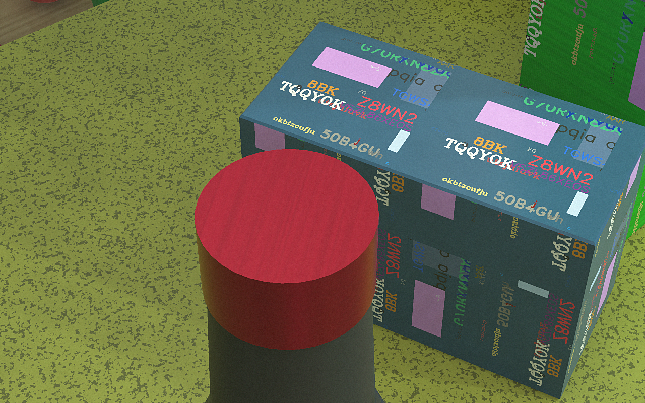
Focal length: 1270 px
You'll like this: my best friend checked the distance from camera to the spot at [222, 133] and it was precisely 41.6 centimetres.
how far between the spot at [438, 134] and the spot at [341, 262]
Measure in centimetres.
It comes to 17.8 centimetres.
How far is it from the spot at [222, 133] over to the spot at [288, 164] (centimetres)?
Straight line: 25.8 centimetres.
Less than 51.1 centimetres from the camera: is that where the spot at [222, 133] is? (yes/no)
yes
